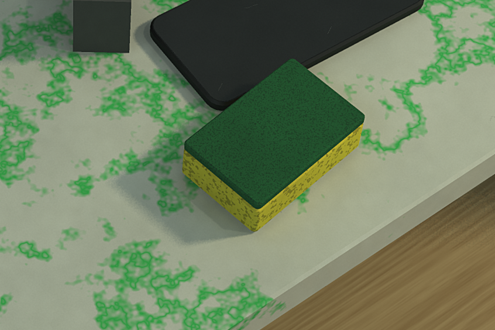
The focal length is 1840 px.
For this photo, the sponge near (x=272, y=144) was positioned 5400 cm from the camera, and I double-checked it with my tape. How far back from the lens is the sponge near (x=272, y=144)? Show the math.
5400 cm can't be right, so I'll go by the picture.
Actual size ~ 9.3 cm
Endpoints: (209, 195), (334, 91)
Apparent size = sqrt((334 - 209)**2 + (195 - 91)**2) = 163 px
Depth = focal length * actual size / apparent size = 1840 * 9.3 / 163 = 105.0 cm
